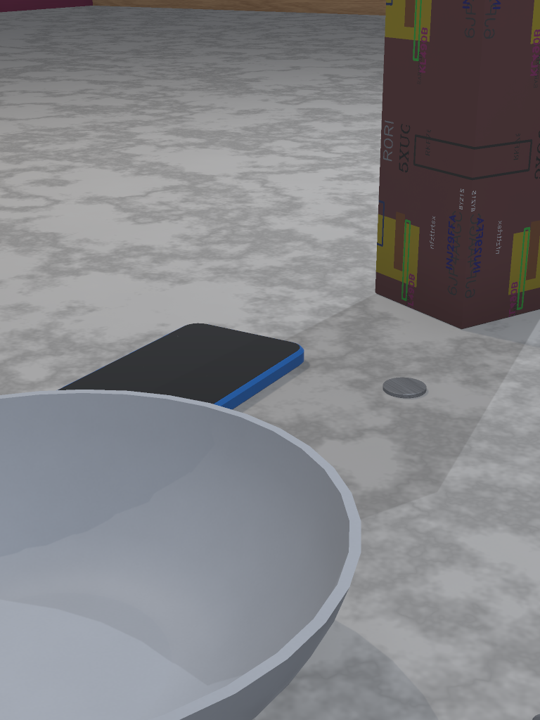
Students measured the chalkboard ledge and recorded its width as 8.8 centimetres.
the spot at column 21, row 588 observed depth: 31.9 centimetres.
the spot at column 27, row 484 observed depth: 34 centimetres.
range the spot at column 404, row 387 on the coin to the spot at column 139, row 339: 14.7 centimetres.
